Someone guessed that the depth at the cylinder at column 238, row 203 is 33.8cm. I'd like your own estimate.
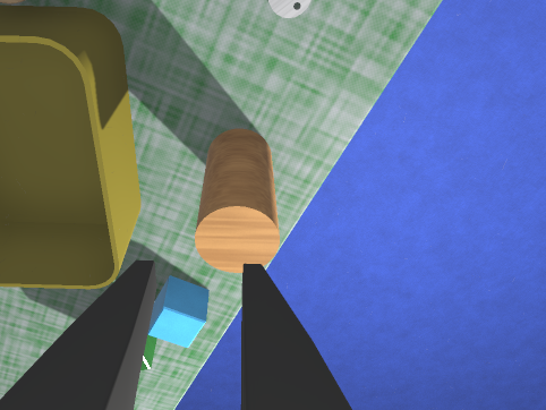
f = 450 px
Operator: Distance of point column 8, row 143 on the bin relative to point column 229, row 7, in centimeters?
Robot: 17.1
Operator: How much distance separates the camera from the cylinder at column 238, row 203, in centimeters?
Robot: 22.1
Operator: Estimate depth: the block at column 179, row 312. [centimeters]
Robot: 33.8
